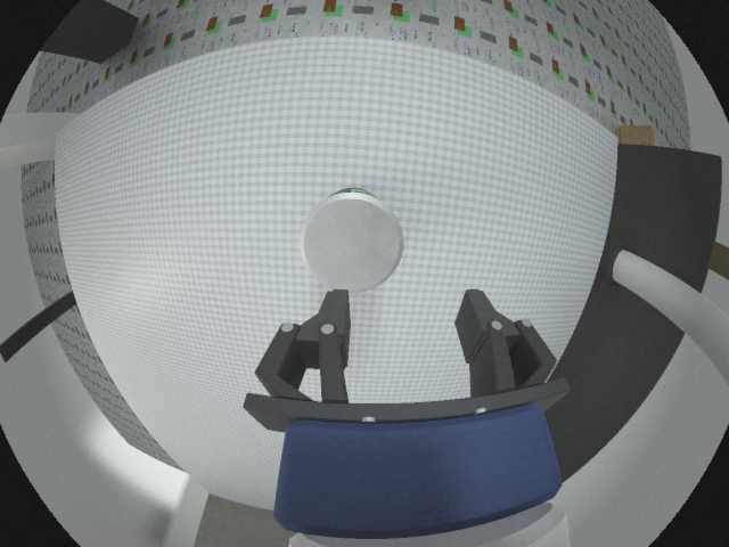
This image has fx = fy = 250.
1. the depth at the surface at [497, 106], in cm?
About 21.9 cm.
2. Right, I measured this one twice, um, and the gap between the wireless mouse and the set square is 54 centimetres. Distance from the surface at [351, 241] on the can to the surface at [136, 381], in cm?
About 66.1 cm.
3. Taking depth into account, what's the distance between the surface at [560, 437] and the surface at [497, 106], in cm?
About 68 cm.
